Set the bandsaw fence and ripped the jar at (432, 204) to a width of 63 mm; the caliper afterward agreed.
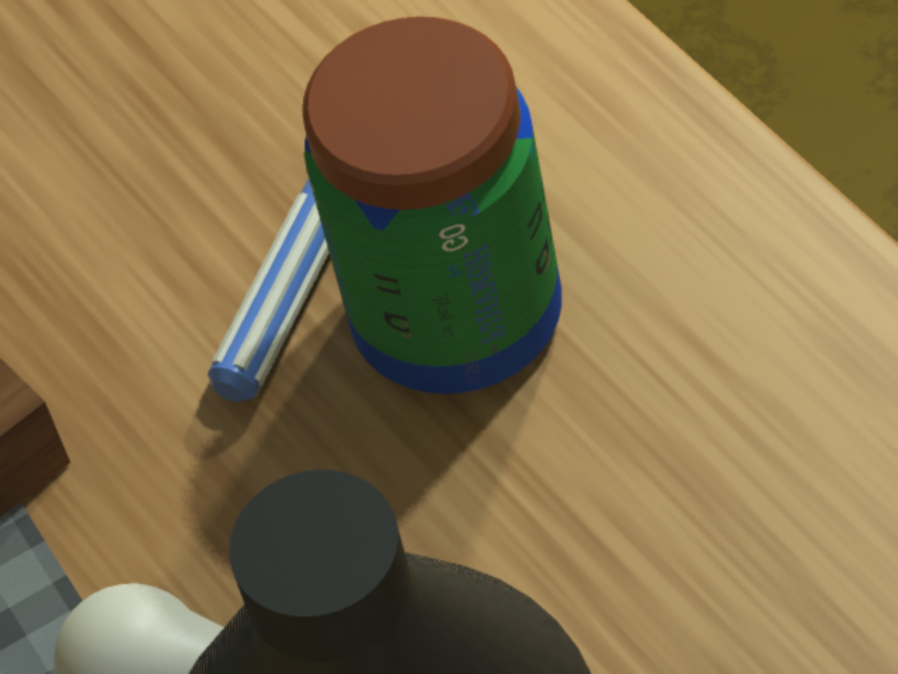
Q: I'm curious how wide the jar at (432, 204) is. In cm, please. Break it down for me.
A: Physical span ≈ 6.3 cm (from the question)
Answer: 6.3 cm
